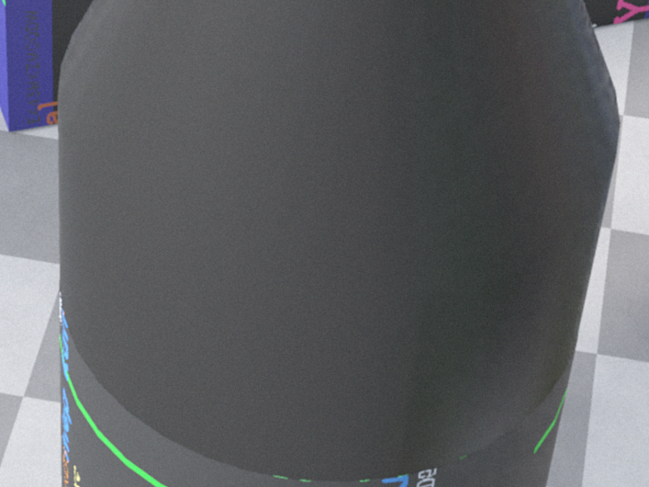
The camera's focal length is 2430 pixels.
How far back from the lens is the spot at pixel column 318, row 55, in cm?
The spot at pixel column 318, row 55 has a depth from the camera of 29.1 cm.
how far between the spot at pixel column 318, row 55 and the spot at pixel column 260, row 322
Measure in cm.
Measured in 3D, the distance from the spot at pixel column 318, row 55 to the spot at pixel column 260, row 322 is 3.7 cm.
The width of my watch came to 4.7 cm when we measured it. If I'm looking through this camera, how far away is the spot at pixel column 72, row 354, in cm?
The depth at the spot at pixel column 72, row 354 is 34.5 cm.
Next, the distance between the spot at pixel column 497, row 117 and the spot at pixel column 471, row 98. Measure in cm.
Between the spot at pixel column 497, row 117 and the spot at pixel column 471, row 98, the distance is 0.5 cm.
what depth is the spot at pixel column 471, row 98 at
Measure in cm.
The camera sees the spot at pixel column 471, row 98 at a depth of 29.7 cm.
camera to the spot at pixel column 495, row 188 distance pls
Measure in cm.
The z-distance from the camera to the spot at pixel column 495, row 188 is 30.3 cm.
